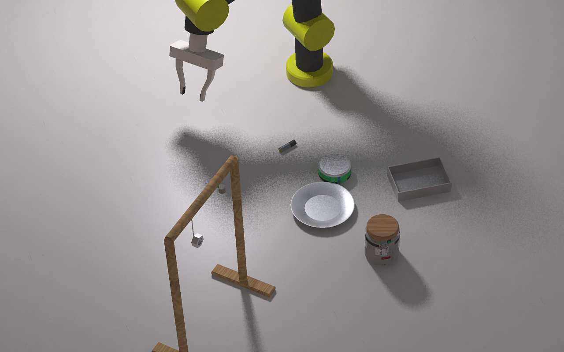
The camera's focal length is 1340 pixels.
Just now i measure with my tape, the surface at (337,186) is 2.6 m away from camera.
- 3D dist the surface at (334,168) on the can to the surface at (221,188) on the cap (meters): 0.5
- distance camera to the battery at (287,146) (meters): 2.7
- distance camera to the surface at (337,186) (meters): 2.6
